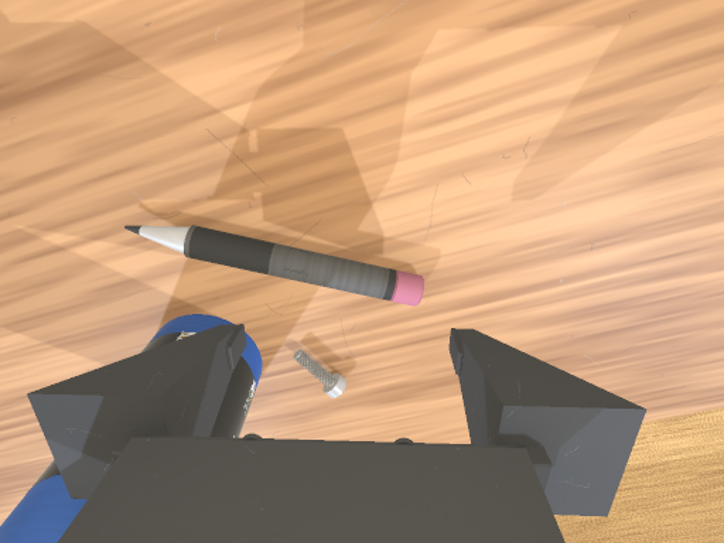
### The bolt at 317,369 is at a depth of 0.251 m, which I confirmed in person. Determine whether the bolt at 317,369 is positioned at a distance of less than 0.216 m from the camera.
Nope.

